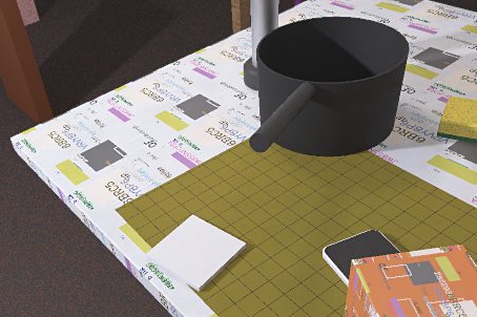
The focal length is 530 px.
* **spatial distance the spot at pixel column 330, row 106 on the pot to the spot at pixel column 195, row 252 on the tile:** 256 millimeters
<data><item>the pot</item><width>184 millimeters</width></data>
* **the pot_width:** 184 millimeters
